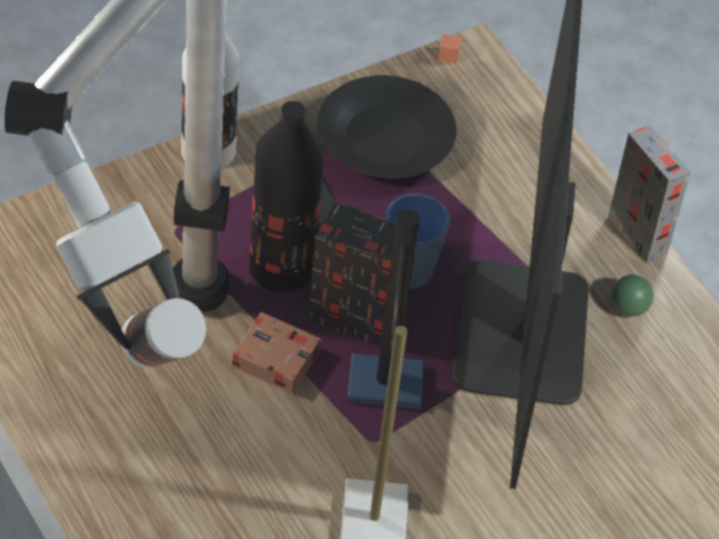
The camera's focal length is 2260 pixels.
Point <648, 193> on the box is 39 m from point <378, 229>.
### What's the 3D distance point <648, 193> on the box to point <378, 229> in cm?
It looks closer to 39 cm, so I'd double-check that 39 m.

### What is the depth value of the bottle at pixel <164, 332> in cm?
~242 cm

